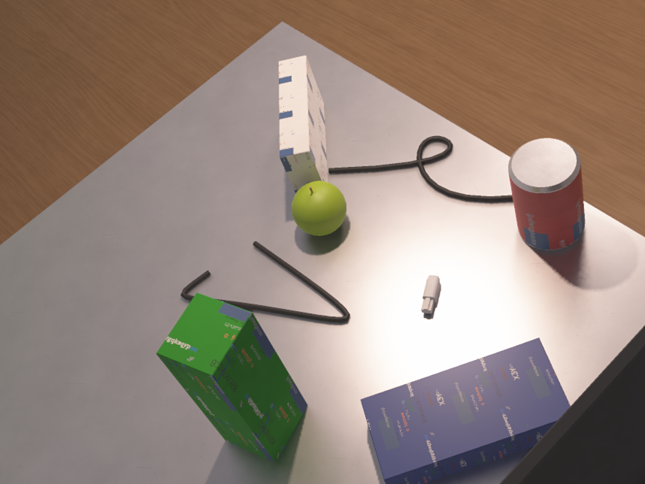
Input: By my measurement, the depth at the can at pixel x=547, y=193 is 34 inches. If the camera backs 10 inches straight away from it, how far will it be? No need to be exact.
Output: 44 inches.
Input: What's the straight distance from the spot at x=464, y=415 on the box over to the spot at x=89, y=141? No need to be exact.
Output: Approx. 58 inches.
